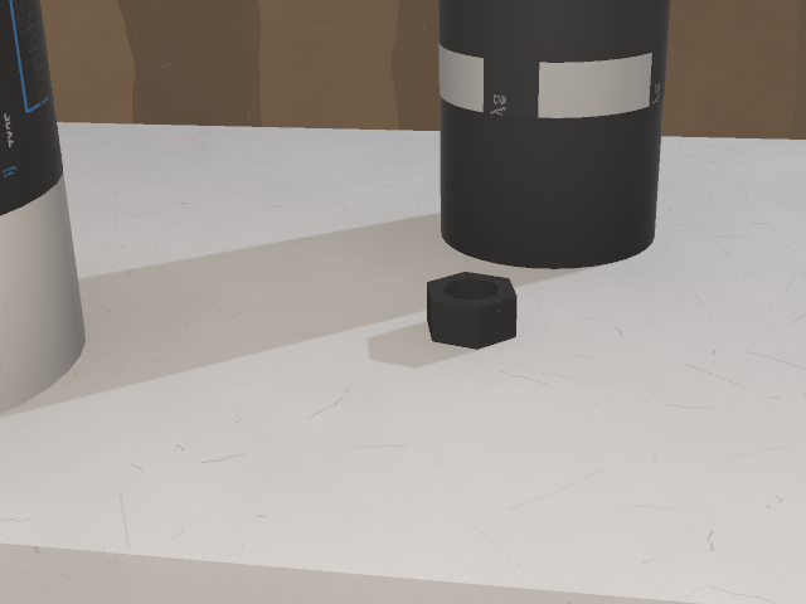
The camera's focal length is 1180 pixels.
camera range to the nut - 25.8 cm
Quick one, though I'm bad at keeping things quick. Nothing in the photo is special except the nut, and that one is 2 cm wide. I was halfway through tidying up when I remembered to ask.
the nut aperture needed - 2 cm
